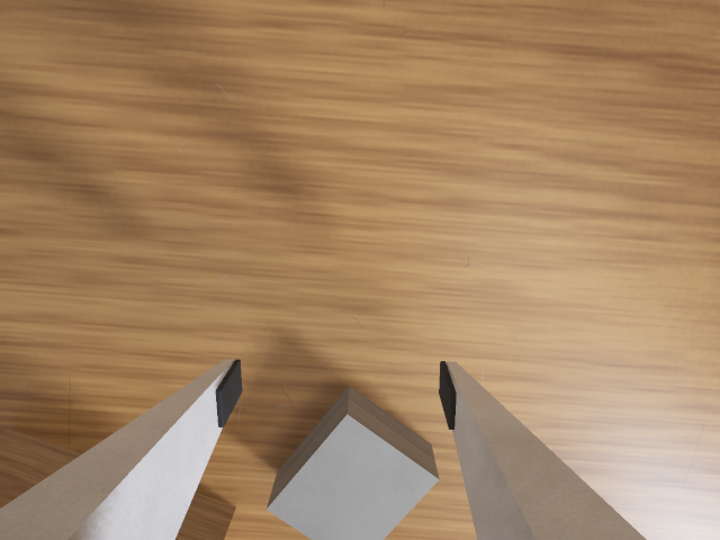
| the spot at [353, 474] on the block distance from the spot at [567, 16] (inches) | 7 |
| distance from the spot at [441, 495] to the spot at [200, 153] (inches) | 7 |
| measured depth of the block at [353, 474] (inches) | 8 |
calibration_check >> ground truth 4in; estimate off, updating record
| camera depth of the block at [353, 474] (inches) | 4 |
